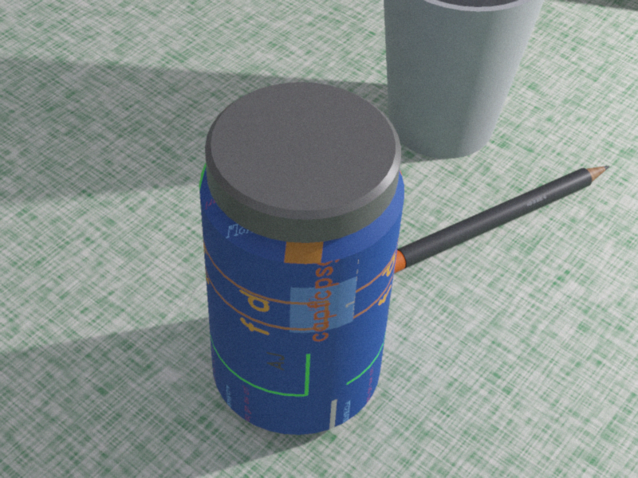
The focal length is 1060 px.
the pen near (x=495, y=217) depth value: 49.5 cm
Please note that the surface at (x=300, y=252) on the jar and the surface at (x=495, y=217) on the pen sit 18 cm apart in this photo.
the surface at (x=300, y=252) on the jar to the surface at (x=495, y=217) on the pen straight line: 18 cm
